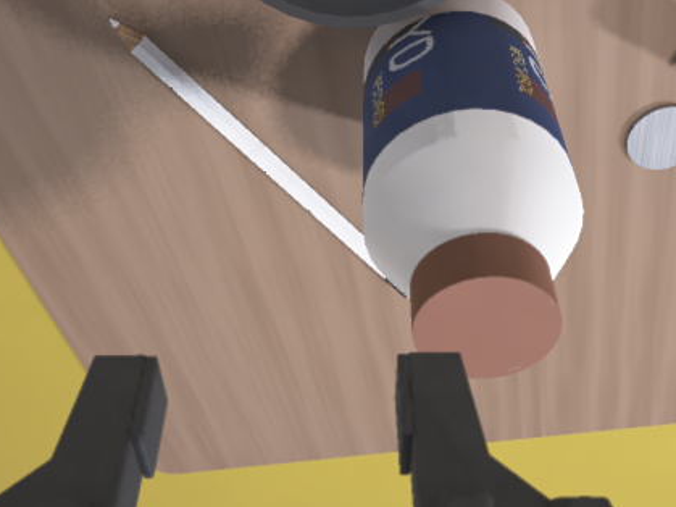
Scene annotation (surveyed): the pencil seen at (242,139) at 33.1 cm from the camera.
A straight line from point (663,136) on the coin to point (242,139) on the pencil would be 17.2 cm long.
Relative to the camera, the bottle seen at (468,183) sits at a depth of 22 cm.
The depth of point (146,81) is 32.5 cm.
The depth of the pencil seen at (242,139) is 33.1 cm.
